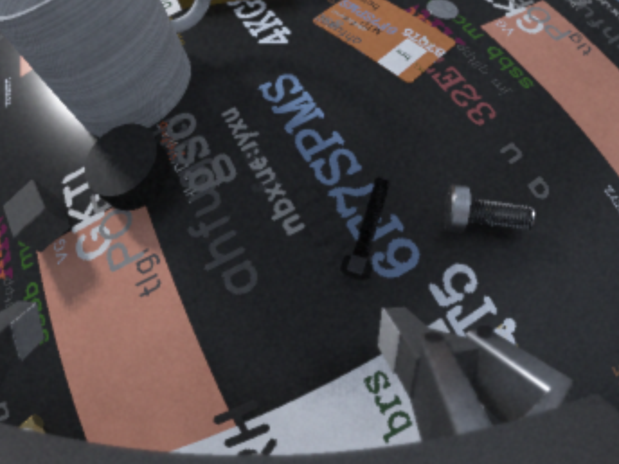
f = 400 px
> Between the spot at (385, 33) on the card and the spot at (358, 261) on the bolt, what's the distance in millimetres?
around 159 mm
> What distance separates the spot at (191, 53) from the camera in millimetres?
around 252 mm
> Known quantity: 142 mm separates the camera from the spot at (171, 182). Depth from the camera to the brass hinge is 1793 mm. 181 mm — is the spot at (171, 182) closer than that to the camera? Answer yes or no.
yes
